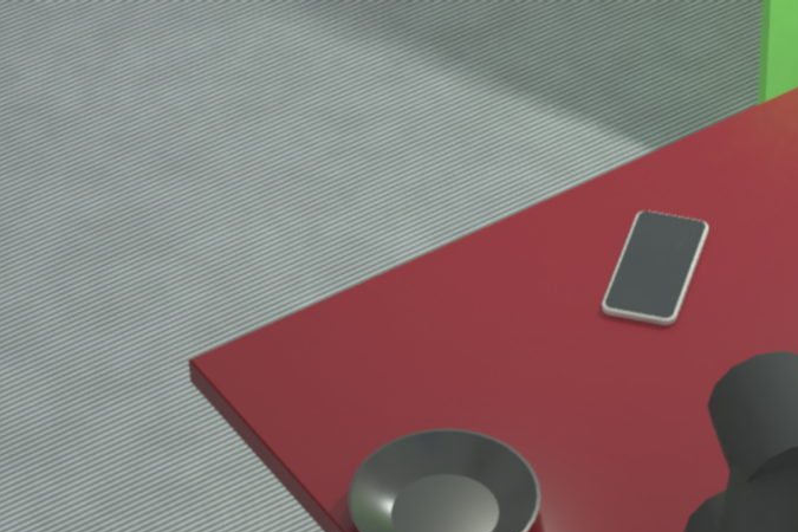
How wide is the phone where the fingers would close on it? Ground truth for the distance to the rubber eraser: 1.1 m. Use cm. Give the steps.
Distance from the camera ≈ 342.3 cm
Edge pixels: (621, 255), (690, 280)
Span in pixels = √((690 − 621)² + (280 − 255)²) = 73 px
Focal length ≈ 3730 px
Actual span = distance from the camera × span in pixels / focal length = 342.3 × 73 / 3730 = 6.7 cm
